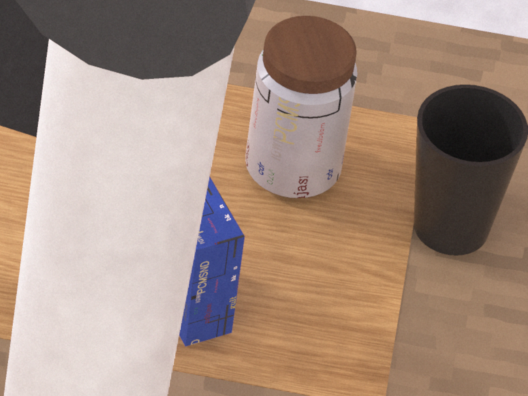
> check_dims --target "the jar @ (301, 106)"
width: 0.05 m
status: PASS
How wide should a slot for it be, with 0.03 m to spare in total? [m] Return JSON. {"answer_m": 0.08}
